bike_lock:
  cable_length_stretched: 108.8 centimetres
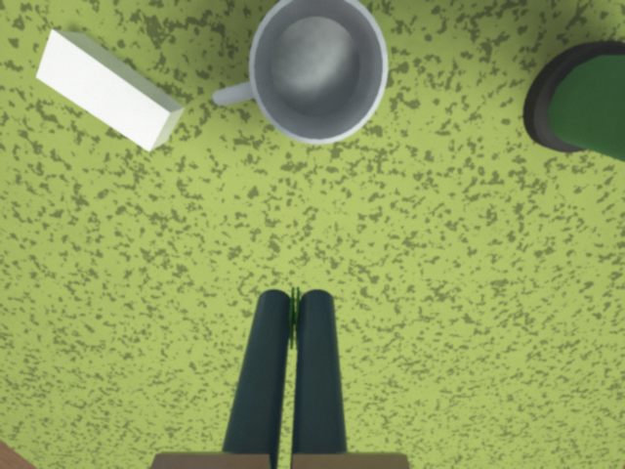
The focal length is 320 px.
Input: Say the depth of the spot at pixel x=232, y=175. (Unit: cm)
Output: 32.2 centimetres
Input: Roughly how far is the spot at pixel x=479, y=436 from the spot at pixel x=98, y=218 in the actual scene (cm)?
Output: 67.2 centimetres
